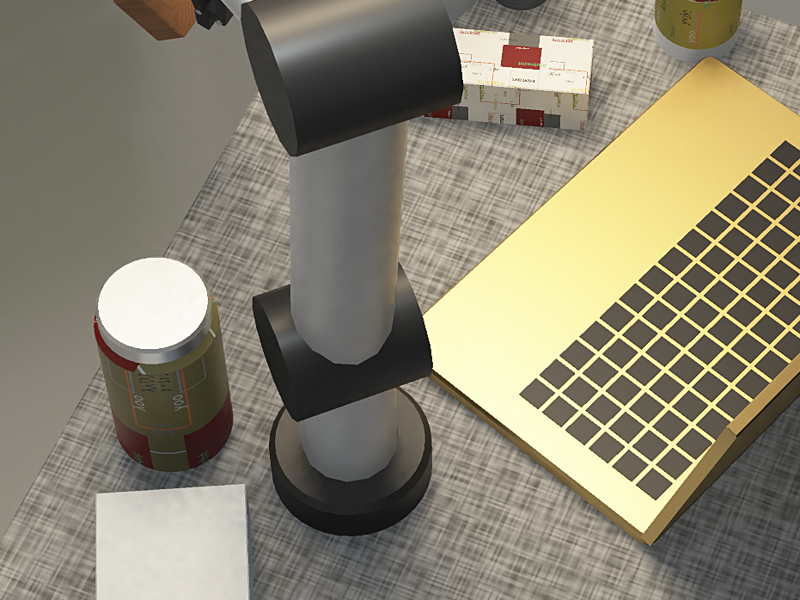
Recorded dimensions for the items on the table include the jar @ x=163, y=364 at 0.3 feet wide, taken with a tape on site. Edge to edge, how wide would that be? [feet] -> 0.3 feet
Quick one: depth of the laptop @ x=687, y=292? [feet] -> 7.4 feet
